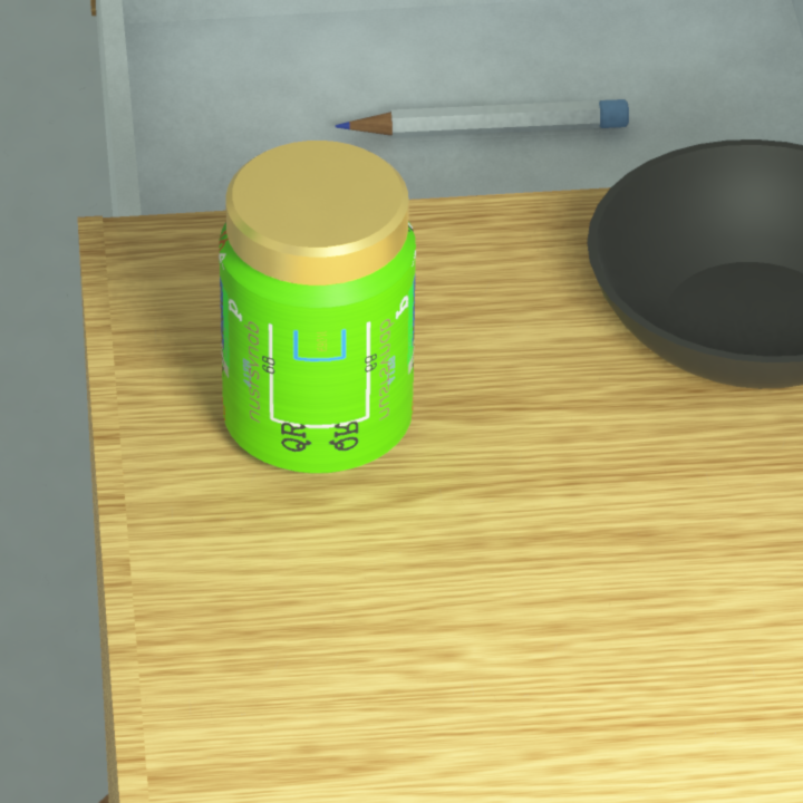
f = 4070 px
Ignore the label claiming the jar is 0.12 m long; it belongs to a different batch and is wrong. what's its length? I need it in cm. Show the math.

Depth ≈ 126.9 cm
Endpoints: (317, 141), (317, 473)
Apparent span = 473 - 141 = 332 px
Physical span = depth × apparent span / focal length = 126.9 × 332 / 4070 = 10.4 cm
